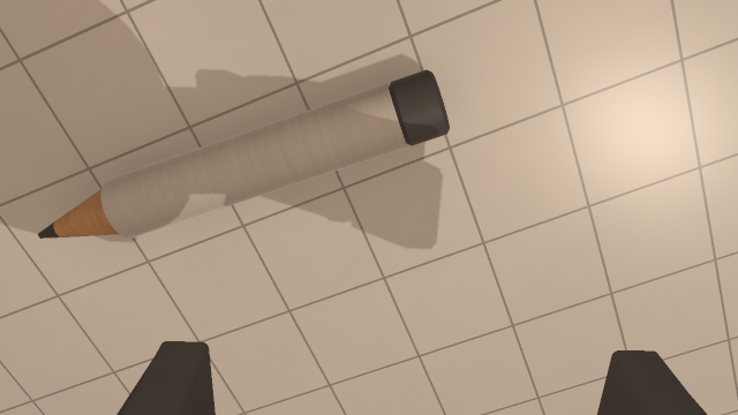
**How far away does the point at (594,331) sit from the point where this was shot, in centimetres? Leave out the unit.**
16.2

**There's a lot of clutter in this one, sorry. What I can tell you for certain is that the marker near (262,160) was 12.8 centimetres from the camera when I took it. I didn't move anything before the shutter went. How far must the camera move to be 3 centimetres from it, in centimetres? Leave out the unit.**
9.8

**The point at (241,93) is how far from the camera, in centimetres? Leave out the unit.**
13.8

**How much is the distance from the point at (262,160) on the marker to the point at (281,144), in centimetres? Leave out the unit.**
0.6

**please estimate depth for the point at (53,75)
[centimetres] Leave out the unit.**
13.5

